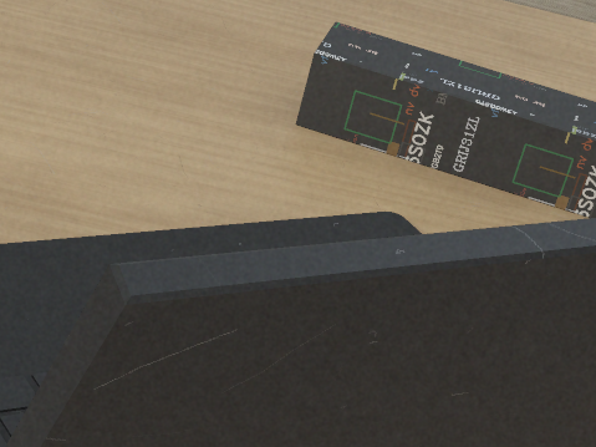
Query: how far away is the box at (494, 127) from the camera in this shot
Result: Roughly 74.9 cm.
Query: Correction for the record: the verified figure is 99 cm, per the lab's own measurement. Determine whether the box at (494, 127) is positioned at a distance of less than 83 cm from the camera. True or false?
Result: false
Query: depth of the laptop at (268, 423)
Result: 42 cm.
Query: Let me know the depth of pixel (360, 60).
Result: It's 100.1 cm away.
